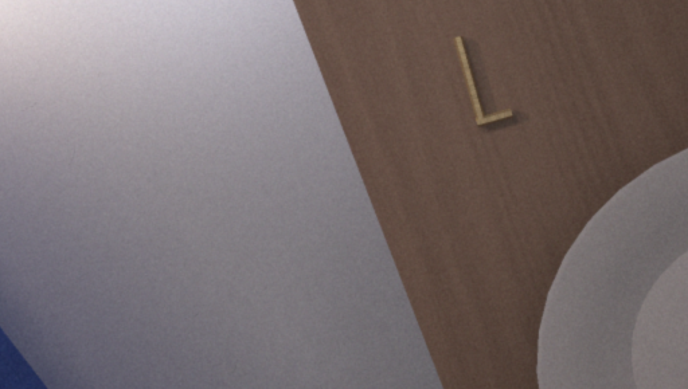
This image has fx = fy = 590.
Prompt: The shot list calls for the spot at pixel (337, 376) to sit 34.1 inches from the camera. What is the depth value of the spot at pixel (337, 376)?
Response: The spot at pixel (337, 376) has a depth from the camera of 15 inches.

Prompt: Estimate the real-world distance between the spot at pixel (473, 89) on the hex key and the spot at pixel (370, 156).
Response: The direct distance between the spot at pixel (473, 89) on the hex key and the spot at pixel (370, 156) works out to 2.9 inches.

